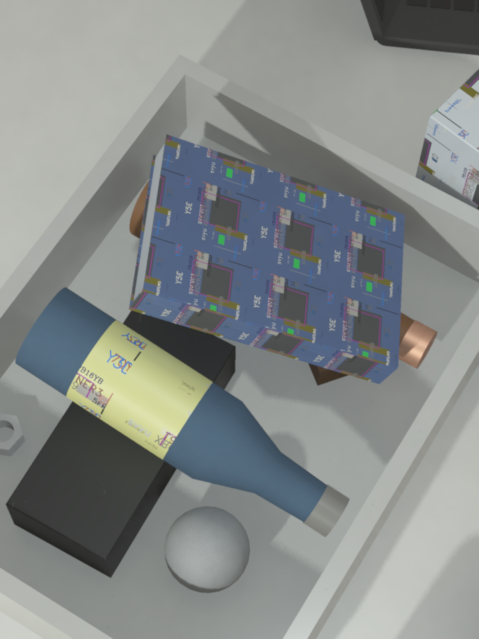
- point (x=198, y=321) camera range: 94.9 cm
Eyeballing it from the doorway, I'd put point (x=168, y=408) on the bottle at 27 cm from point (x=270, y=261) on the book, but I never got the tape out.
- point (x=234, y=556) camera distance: 94.7 cm
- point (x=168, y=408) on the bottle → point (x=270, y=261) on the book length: 12.4 cm
